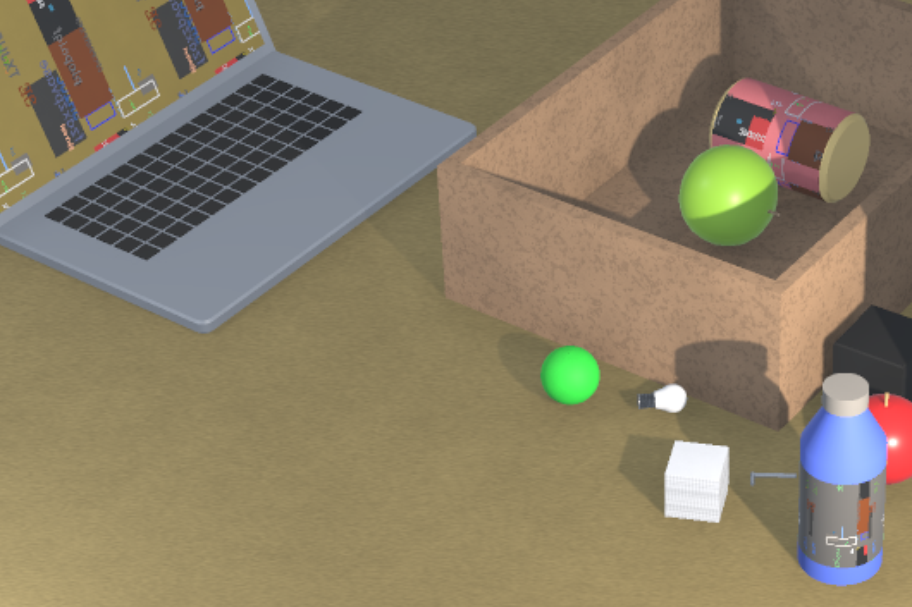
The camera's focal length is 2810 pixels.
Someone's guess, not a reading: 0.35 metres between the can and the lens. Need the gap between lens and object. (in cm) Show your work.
Real size ≈ 6.8 cm
Edges: (776, 178), (803, 96)
Apparent size = √((803 - 776)² + (178 - 96)²) = 86 px
Depth = focal length × real size / apparent size = 2810 × 6.8 / 86 = 222.2 cm
